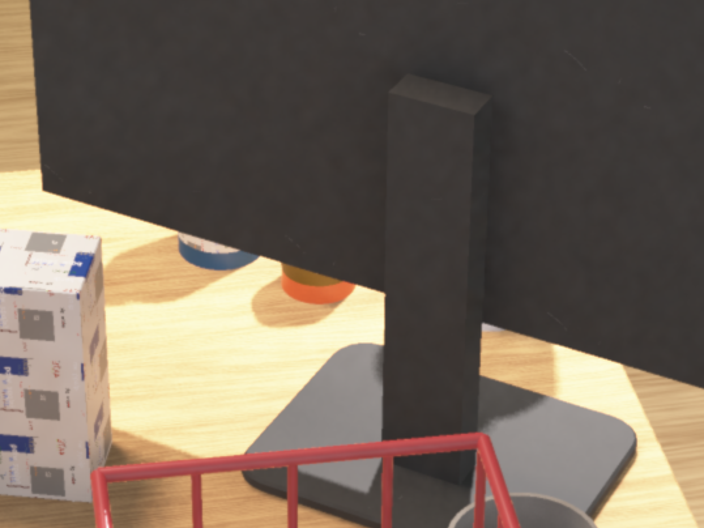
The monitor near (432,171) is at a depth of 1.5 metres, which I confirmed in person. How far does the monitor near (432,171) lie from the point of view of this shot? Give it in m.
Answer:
1.5 m
